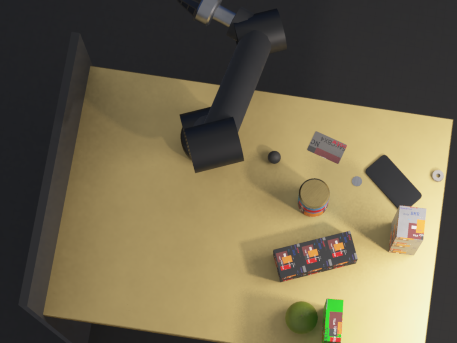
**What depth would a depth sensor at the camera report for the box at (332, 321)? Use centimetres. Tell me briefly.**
It's about 316 cm away.

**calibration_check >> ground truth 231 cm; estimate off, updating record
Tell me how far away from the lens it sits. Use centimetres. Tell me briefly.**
The depth is 231 cm.

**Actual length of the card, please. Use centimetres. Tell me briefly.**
6 cm end to end.

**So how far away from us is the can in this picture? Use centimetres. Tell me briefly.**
That's 239 cm.

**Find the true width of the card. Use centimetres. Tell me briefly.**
4 cm

